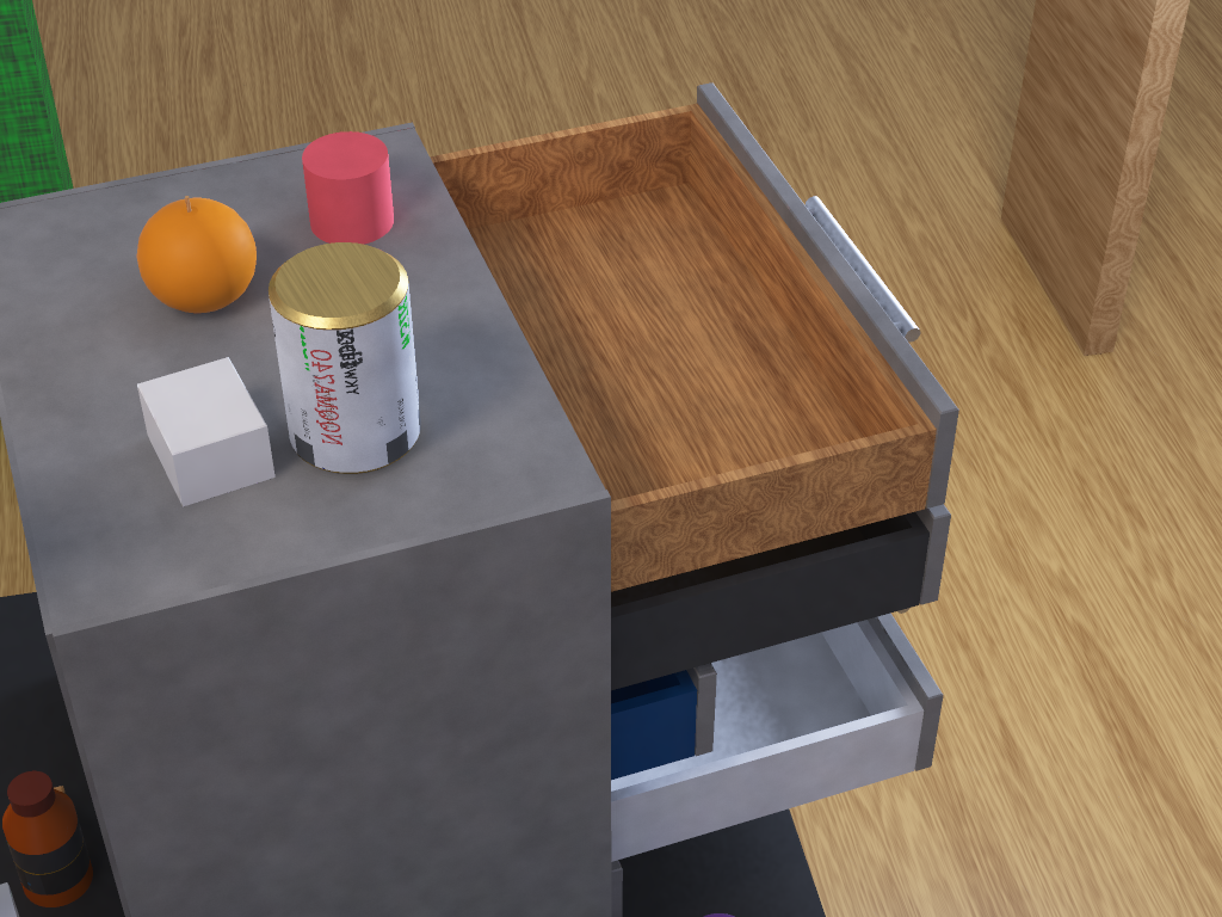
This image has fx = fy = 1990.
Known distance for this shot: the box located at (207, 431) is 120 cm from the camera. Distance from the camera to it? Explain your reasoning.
Depth = 120.0 cm (your figure)
There's nothing to calculate: the depth is 120.0 cm.
